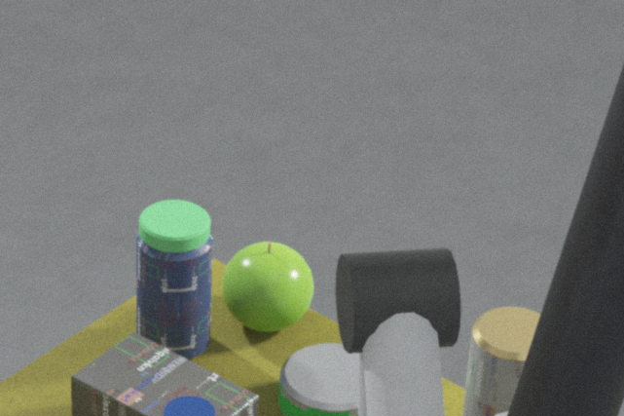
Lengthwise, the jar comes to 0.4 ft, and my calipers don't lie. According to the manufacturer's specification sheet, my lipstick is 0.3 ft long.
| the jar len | 0.4 ft |
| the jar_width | 0.2 ft |
